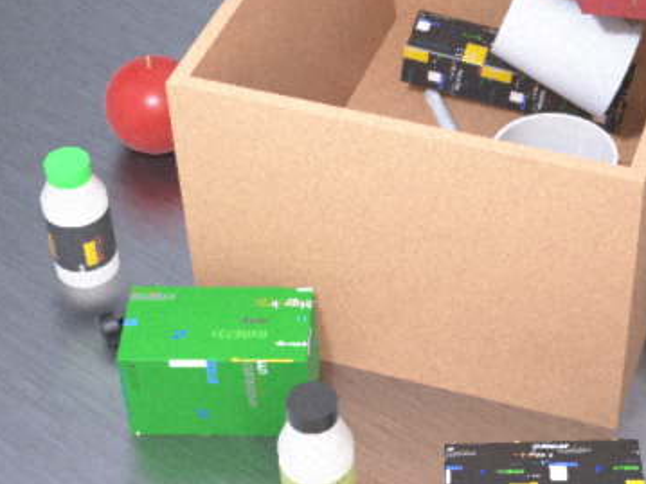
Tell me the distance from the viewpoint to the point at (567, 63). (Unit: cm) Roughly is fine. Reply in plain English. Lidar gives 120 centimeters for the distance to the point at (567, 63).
120 centimeters, going by the figure you gave.
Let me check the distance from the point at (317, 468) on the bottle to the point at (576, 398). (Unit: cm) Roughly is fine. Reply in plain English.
I get 21 centimeters.
